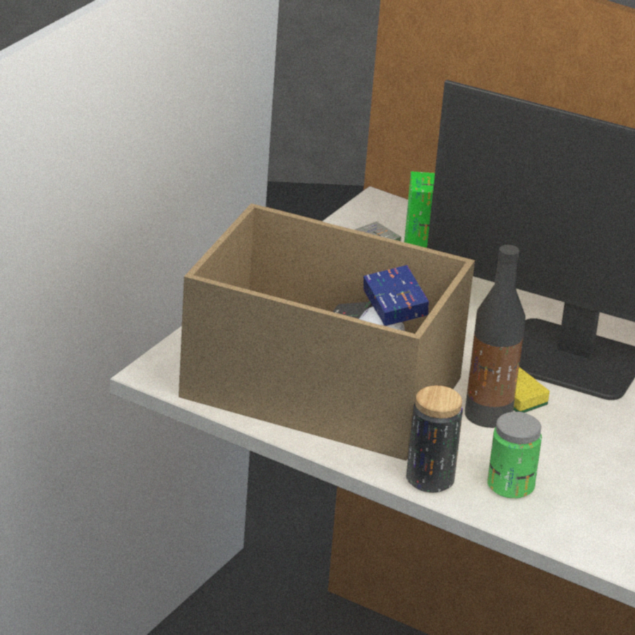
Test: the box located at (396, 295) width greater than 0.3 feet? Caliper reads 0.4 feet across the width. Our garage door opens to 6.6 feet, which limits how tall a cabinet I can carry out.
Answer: yes
